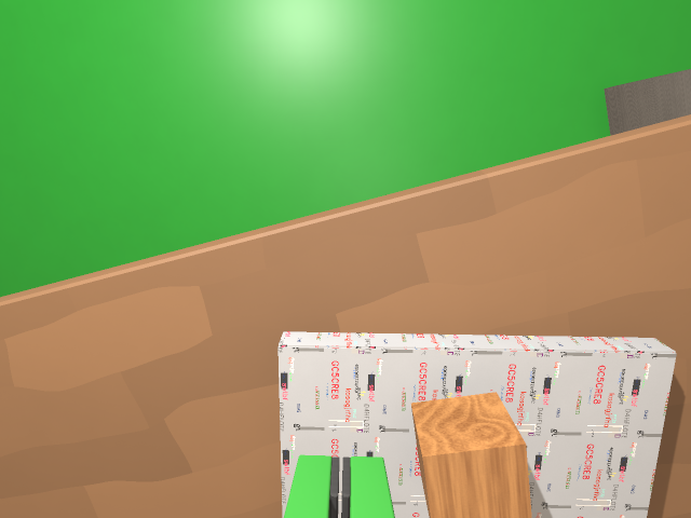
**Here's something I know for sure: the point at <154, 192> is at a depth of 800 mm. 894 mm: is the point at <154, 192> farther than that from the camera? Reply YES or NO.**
NO

